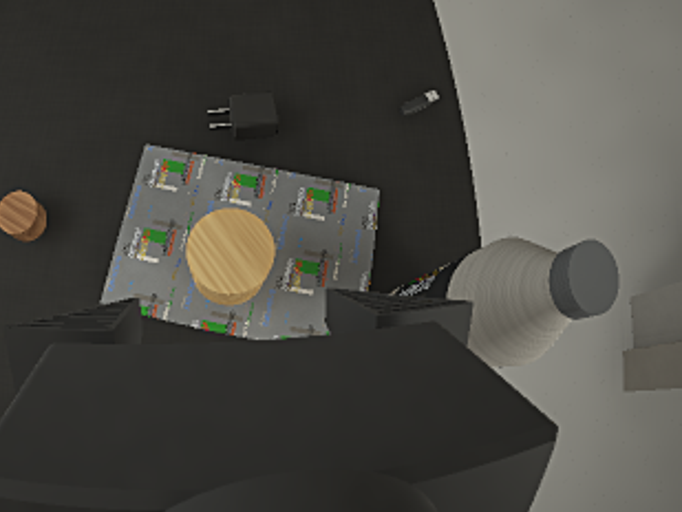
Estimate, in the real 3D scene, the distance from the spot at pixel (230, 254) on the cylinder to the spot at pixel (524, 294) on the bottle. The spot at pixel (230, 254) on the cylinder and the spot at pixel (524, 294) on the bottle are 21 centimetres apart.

21 centimetres.

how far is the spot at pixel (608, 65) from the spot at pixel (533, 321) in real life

288.3 centimetres.

